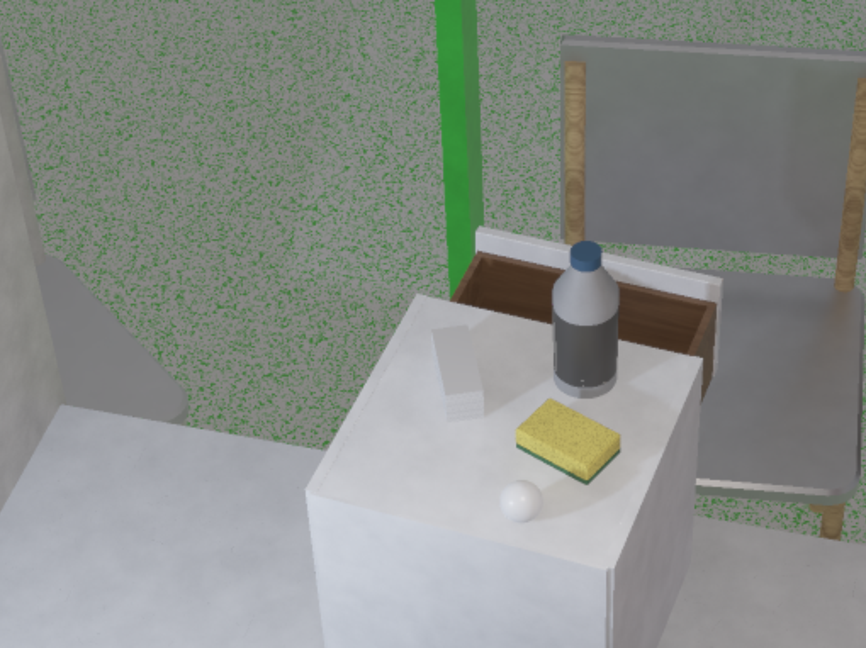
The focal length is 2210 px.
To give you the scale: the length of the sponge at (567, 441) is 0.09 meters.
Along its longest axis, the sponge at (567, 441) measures 0.09 meters.
